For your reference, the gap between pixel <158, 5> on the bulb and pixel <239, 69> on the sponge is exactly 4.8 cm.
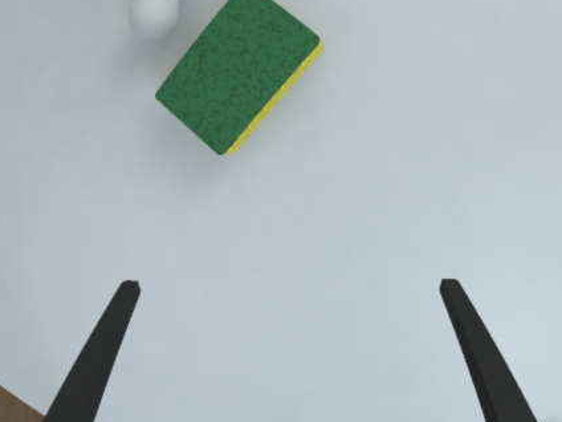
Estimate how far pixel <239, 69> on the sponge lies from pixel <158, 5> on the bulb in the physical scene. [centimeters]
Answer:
4.8
